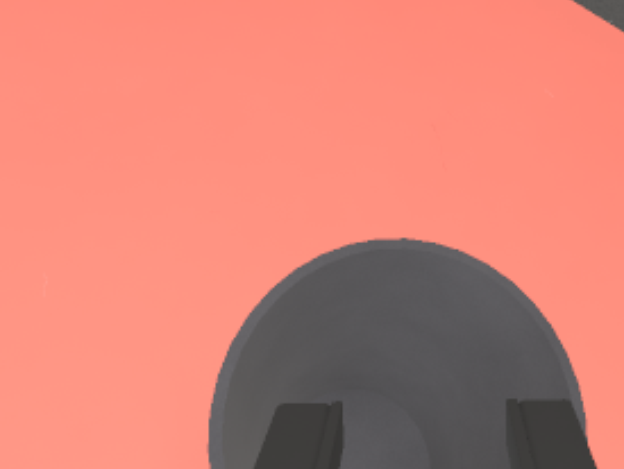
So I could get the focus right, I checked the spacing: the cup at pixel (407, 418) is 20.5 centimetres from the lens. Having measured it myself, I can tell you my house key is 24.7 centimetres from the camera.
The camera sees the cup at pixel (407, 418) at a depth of 20.5 centimetres.
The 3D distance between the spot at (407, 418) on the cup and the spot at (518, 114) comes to 11.9 centimetres.
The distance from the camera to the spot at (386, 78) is 25.6 centimetres.
